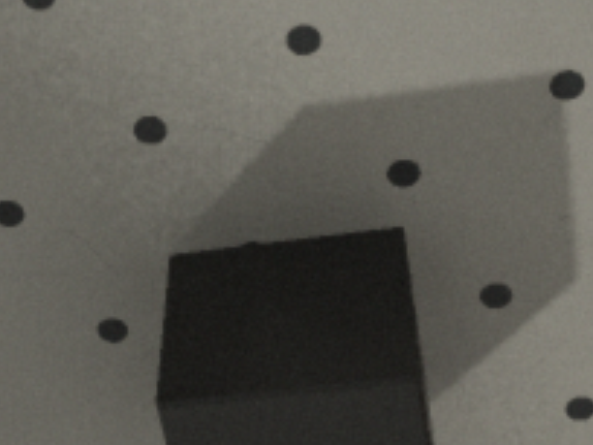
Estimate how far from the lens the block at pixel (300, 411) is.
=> Roughly 18.4 cm
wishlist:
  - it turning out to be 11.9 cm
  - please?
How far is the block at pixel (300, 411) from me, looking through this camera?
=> Roughly 18.4 cm
